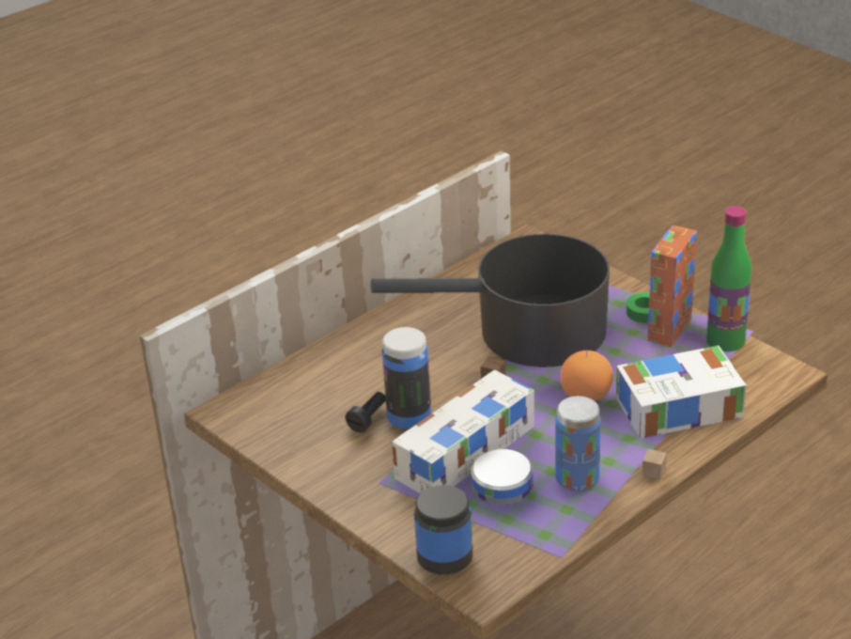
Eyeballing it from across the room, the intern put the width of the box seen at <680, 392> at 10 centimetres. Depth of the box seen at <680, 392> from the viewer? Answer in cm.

232 centimeters.

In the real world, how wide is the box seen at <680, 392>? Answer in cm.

11 centimeters.

